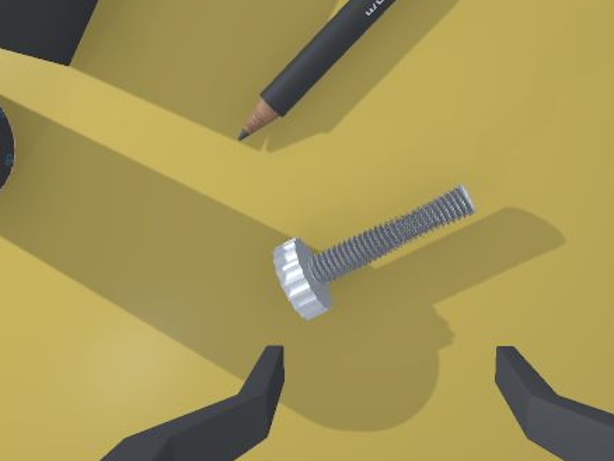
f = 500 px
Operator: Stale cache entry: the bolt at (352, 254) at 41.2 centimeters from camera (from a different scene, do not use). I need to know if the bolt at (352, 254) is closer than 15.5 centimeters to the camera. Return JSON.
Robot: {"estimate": false}
